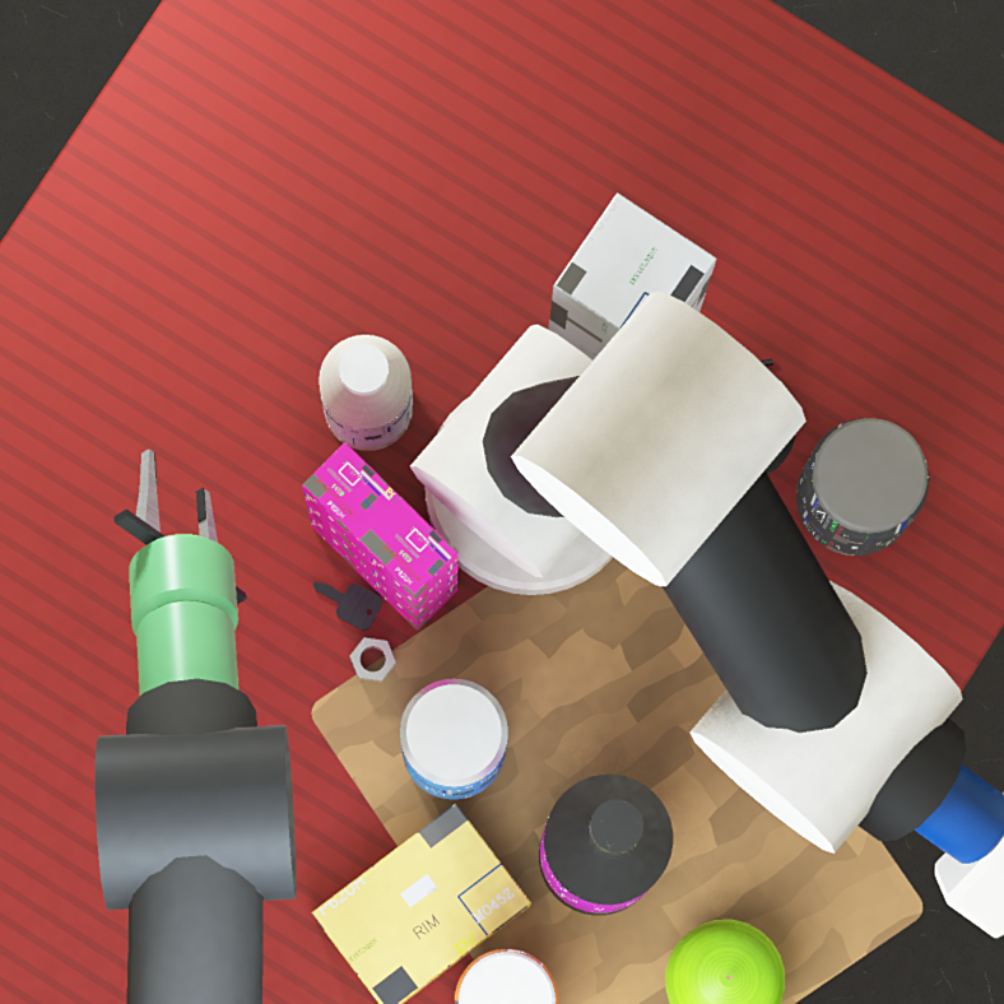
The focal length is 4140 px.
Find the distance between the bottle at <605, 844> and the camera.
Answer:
234 cm.
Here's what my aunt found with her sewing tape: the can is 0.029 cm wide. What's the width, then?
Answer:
That 0.029 cm doesn't fit this picture. I'd estimate 6 cm.
